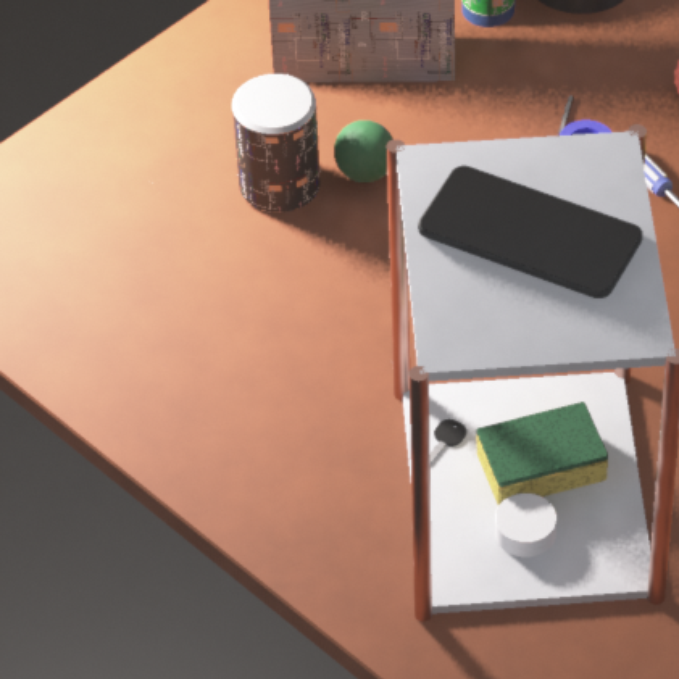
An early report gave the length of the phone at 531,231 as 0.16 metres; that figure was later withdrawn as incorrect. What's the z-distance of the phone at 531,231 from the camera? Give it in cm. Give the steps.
Real size ≈ 16.1 cm
Endpoints: (434, 196), (627, 265)
Size in the image = √((627 - 434)² + (265 - 196)²) = 205 px
Focal length ≈ 3050 px
Depth = focal length · real size / size in the image = 3050 · 16.1 / 205 = 239.5 cm
